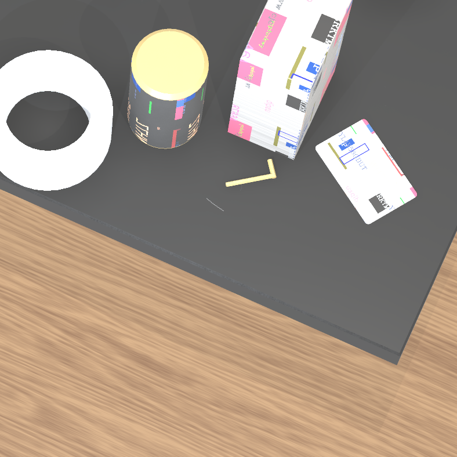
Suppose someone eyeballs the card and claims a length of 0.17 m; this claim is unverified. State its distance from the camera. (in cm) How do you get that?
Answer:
True span ≈ 8.6 cm
Endpoints: (339, 132), (392, 210)
Span in the image = √((392 - 339)² + (210 - 132)²) = 94 px
Focal length ≈ 2780 px
Depth = focal length × true span / span in the image = 2780 × 8.6 / 94 = 254.3 cm
